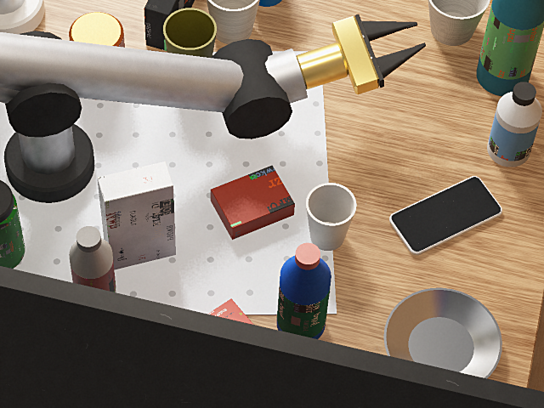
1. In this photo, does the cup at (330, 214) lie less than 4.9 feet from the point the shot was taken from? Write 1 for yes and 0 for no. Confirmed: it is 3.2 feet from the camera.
1
